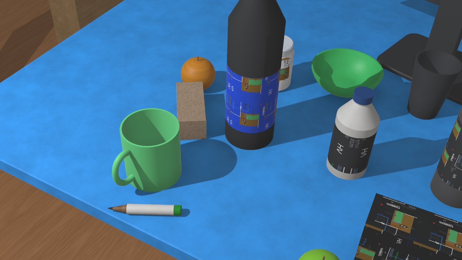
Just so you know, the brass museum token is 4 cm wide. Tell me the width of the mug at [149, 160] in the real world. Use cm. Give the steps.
Distance ≈ 81.9 cm
Edges: (121, 144), (180, 155)
Size in pixels = √((180 - 121)² + (155 - 144)²) = 60 px
Focal length ≈ 530 px
Actual size = distance · size in pixels / focal length = 81.9 · 60 / 530 = 9.3 cm
